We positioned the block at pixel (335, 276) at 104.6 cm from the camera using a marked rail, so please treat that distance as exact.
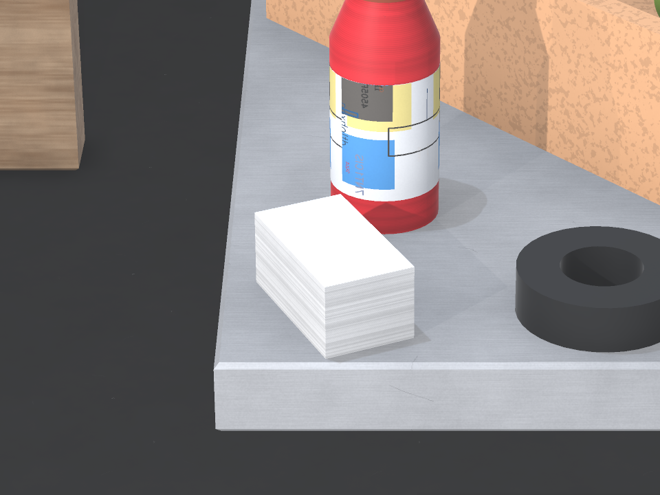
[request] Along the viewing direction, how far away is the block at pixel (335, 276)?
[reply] 104.6 cm
